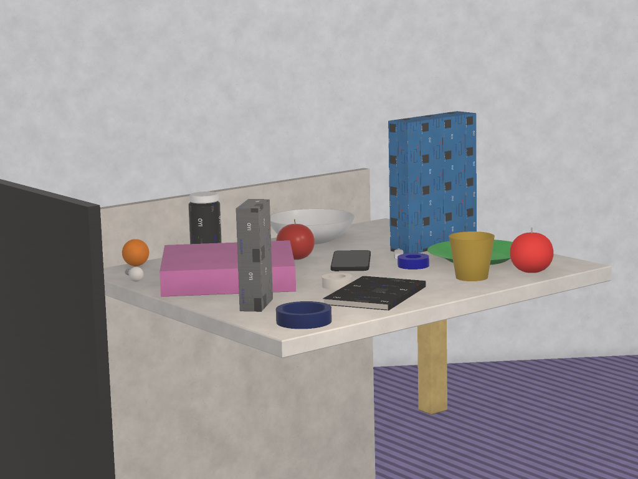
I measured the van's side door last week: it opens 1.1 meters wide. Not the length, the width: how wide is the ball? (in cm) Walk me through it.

Distance: about 298.6 cm
Endpoints: (122, 252), (148, 252)
Size in the image = 148 - 122 = 26 px
Focal length: about 1500 px
Actual size = distance * size in the image / focal length = 298.6 * 26 / 1500 = 5.2 cm
